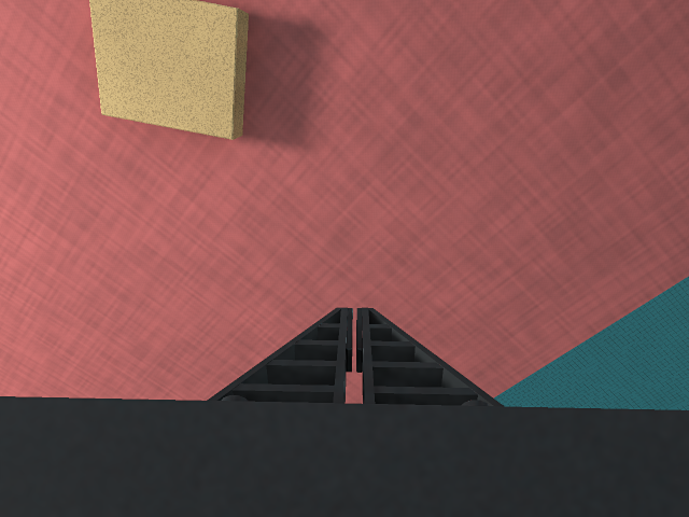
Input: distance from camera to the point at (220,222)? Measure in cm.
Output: Approximately 30.9cm
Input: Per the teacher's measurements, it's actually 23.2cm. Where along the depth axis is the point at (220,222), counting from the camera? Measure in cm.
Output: 23.2cm
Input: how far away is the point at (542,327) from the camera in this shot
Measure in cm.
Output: Approximately 24.9cm
